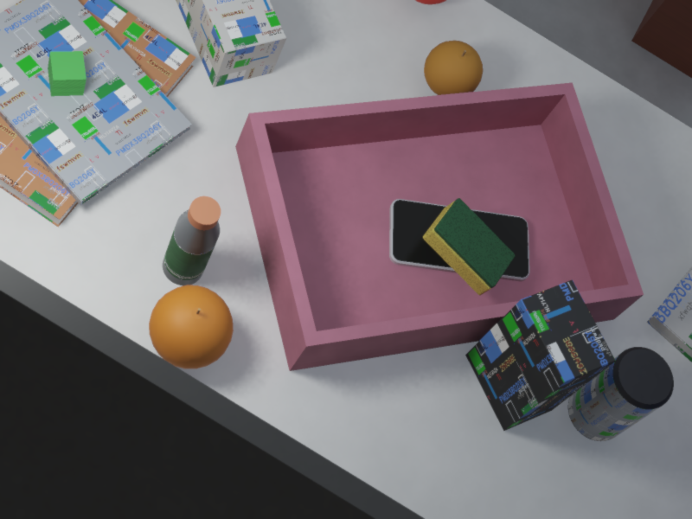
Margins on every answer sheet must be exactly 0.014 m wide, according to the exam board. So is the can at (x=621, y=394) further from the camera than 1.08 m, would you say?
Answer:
Yes
